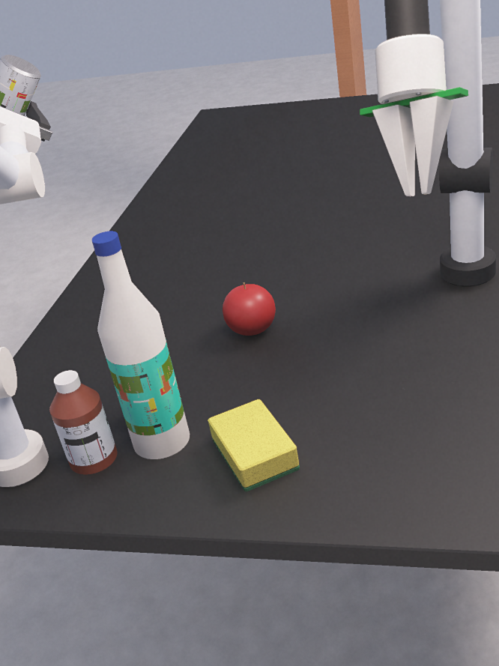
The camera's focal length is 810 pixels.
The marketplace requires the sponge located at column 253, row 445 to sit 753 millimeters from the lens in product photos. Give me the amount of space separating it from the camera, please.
984 millimeters

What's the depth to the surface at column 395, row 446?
997 millimeters

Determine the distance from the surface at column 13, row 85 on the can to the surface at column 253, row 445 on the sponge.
717 millimeters

